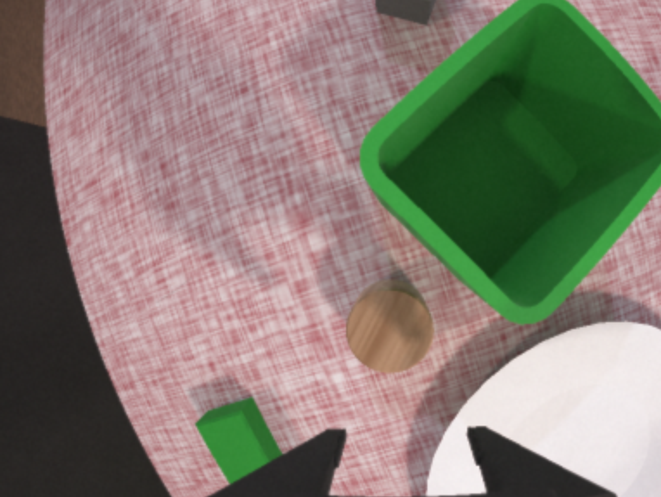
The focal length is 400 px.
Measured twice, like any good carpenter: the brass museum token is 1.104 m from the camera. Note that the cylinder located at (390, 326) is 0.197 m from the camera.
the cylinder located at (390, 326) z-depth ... 0.197 m
